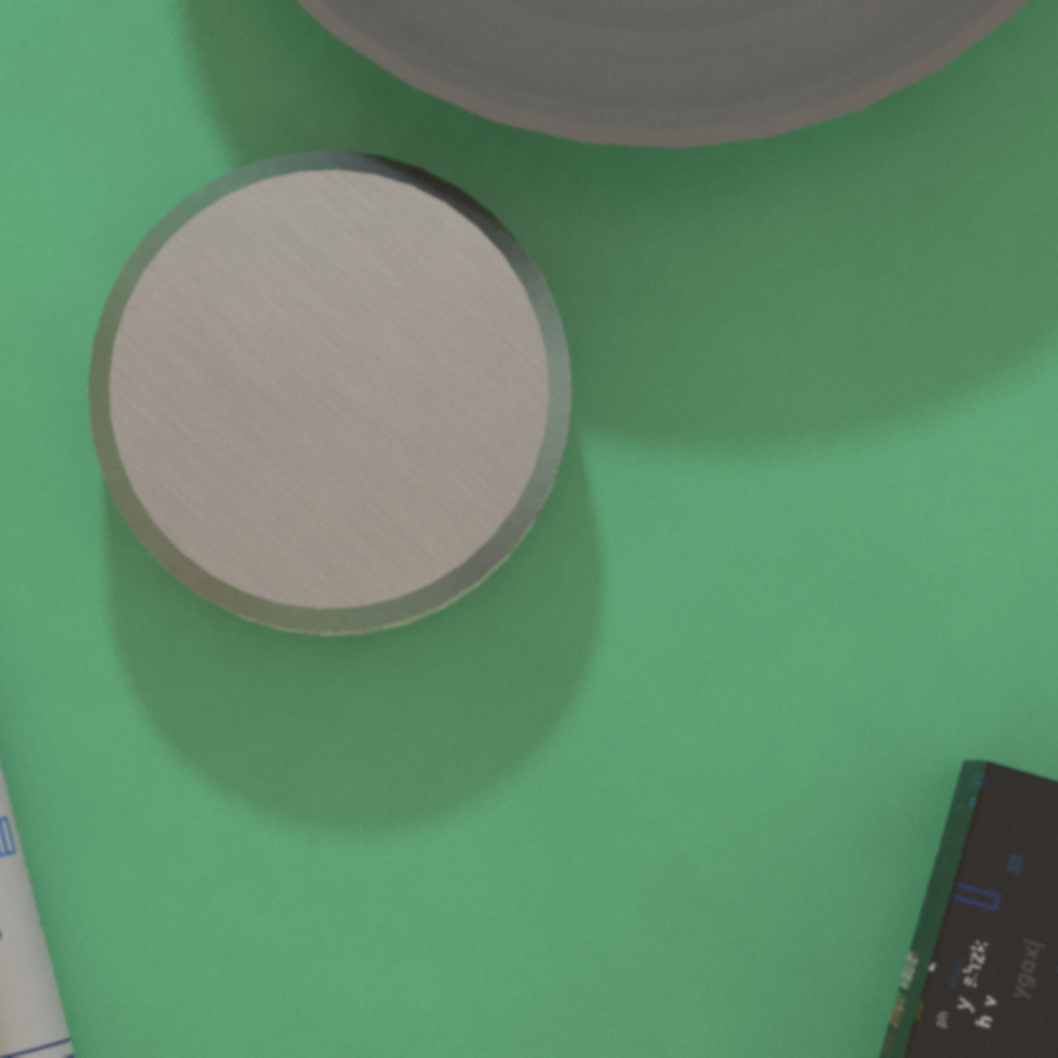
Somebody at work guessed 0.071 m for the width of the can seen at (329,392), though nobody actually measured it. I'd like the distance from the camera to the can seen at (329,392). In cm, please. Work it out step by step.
True size ~ 8.4 cm
Opposite edges: (114, 283), (544, 498)
Size in the image = sqrt((544 - 114)**2 + (498 - 283)**2) = 481 px
Focal length ~ 4800 px
Depth = focal length * true size / size in the image = 4800 * 8.4 / 481 = 83.8 cm
